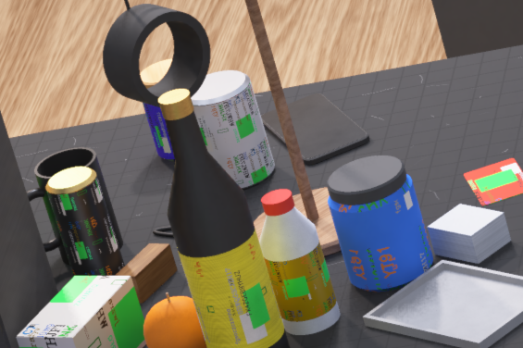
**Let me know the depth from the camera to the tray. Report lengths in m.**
4.1 m

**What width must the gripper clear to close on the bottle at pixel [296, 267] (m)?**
0.05 m

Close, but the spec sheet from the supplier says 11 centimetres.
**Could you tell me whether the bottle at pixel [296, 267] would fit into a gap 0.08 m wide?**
no

